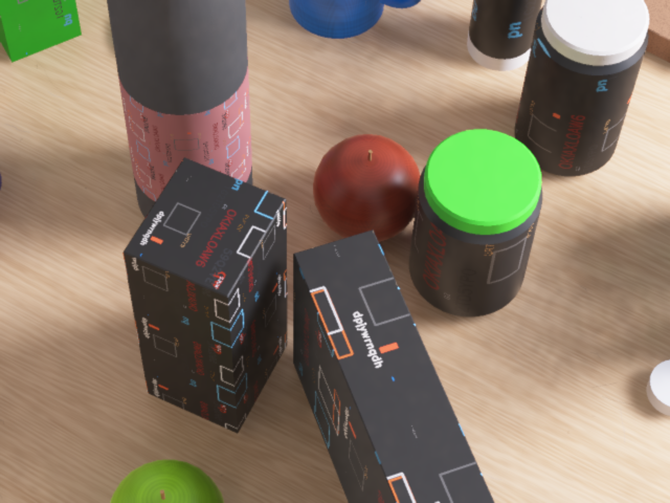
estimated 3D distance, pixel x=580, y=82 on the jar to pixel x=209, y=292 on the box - 13.1 inches.
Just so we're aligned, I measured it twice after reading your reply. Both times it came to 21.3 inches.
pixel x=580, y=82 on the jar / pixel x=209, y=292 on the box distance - 21.3 inches.
